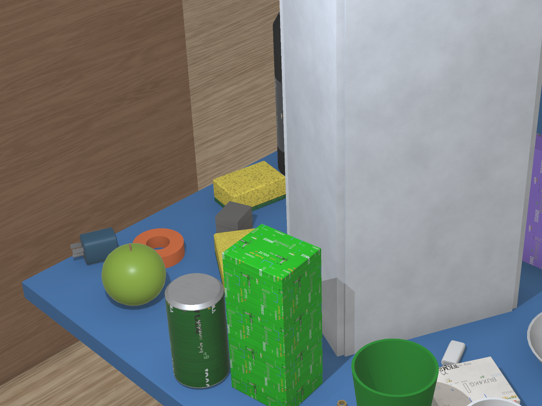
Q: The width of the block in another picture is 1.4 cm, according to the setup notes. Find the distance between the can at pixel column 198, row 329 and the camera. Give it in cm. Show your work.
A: Actual span ~ 6.5 cm
Endpoints: (169, 333), (226, 327)
Span in pixels = sqrt((226 - 169)**2 + (333 - 327)**2) = 57 px
Focal length ~ 1090 px
Depth = focal length * actual span / span in pixels = 1090 * 6.5 / 57 = 124.3 cm
